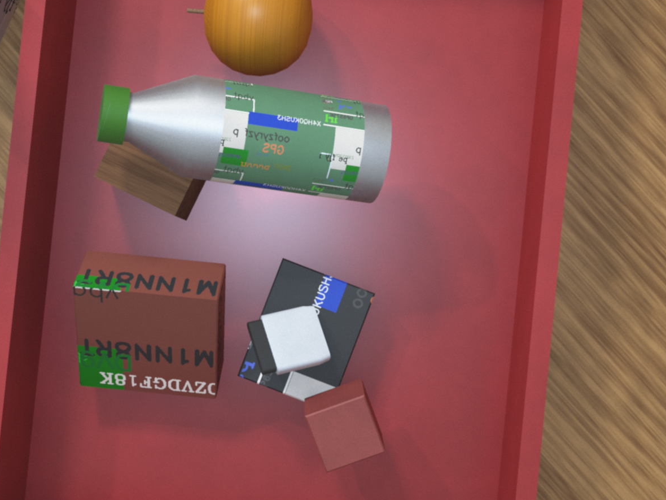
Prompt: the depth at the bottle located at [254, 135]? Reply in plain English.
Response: The depth of the bottle located at [254, 135] is 0.66 m.

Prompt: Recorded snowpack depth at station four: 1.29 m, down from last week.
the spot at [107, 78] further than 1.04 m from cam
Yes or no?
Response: no

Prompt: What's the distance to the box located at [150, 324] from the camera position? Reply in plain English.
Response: In camera coordinates, the box located at [150, 324] has a depth of 0.7 m.

